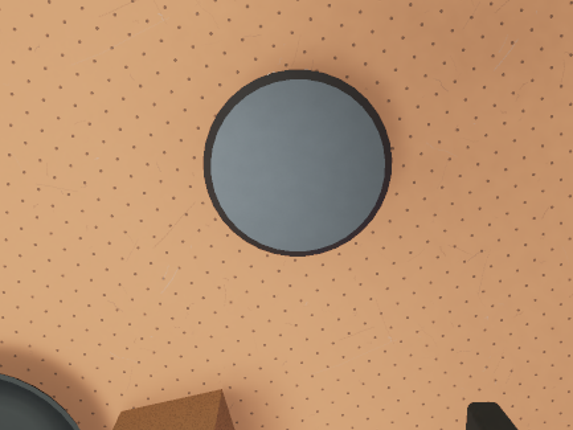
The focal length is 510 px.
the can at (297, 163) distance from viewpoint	224 millimetres.
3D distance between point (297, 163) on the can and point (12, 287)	172 millimetres.
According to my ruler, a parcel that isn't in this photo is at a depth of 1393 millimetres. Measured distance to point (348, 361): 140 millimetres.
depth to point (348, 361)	140 millimetres.
